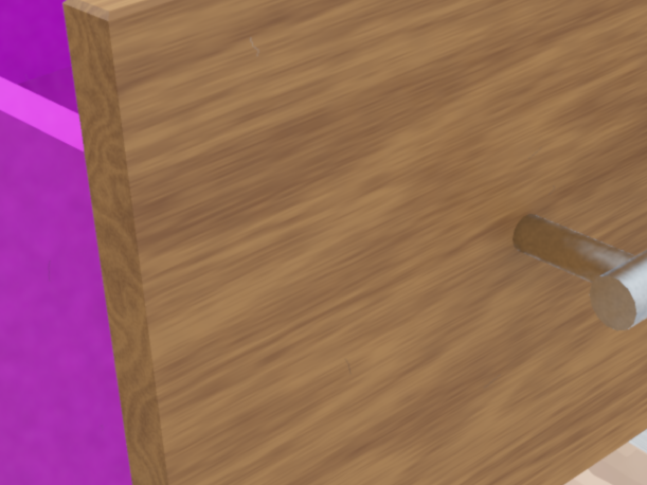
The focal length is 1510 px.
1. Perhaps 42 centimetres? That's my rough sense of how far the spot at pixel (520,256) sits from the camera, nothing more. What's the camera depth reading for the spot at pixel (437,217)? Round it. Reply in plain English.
It's roughly 28 centimetres from the lens.
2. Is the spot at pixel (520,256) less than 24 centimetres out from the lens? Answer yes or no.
No
